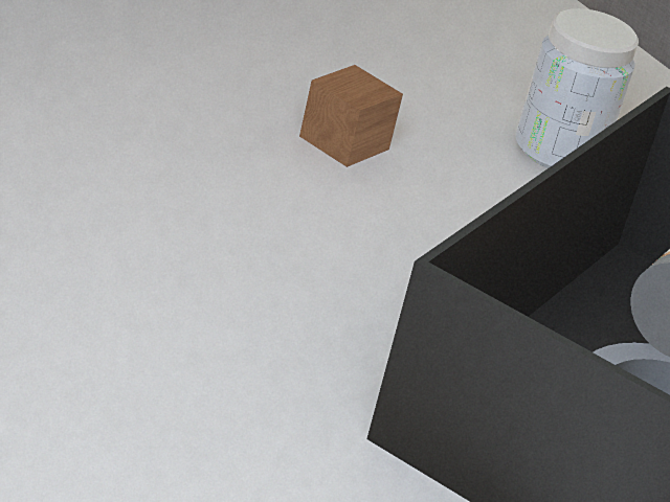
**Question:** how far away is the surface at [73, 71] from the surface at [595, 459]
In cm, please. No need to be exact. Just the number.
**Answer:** 52

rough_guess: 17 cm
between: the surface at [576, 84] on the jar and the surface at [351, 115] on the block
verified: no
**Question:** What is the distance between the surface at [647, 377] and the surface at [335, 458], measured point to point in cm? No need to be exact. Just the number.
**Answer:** 19

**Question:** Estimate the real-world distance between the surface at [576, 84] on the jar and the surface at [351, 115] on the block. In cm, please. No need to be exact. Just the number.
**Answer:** 16

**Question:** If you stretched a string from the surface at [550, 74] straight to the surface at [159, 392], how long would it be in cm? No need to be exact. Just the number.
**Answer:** 40

